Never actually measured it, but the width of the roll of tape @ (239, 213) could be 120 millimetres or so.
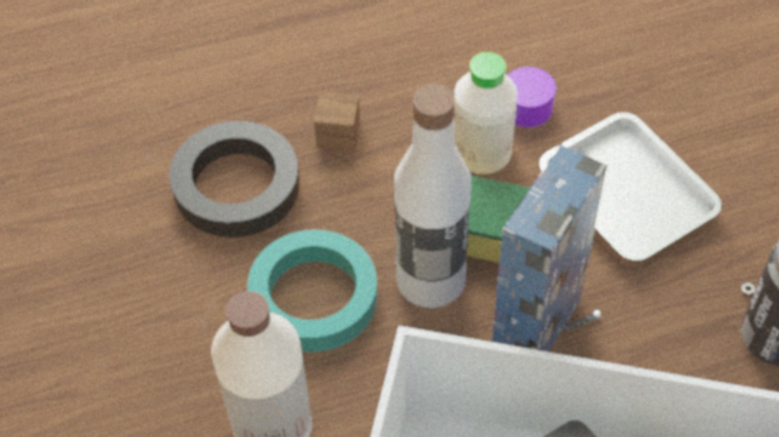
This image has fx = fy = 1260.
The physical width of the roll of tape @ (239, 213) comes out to 114 millimetres.
